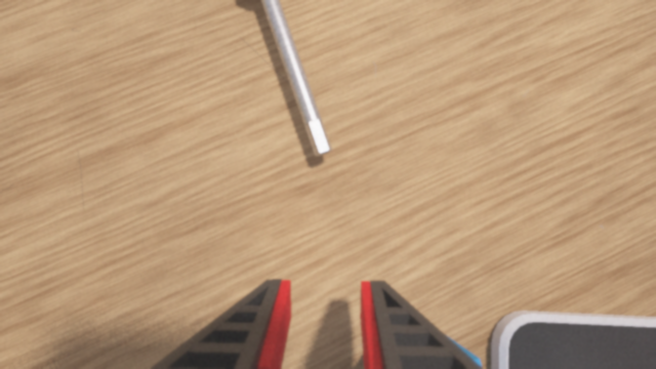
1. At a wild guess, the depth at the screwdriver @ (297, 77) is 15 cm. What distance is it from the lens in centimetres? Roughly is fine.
12
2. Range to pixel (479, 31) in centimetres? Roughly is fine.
14
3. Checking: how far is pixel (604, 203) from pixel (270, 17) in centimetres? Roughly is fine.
12
